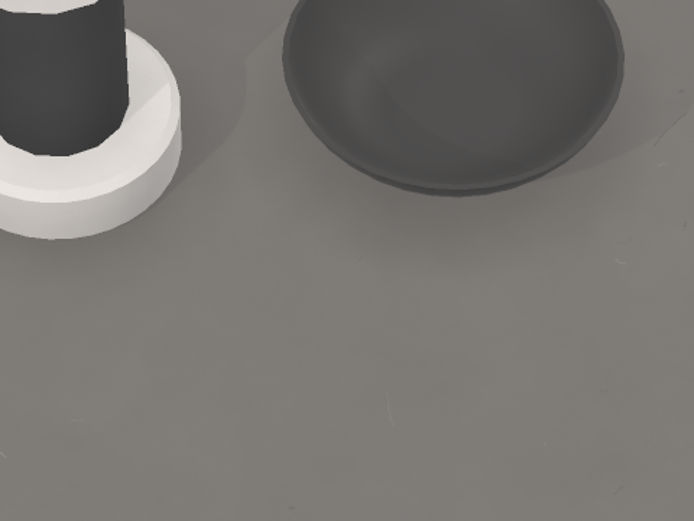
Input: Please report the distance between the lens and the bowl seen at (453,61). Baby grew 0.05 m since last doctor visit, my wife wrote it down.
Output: 1.89 m
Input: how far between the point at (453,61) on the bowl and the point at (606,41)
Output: 0.08 m
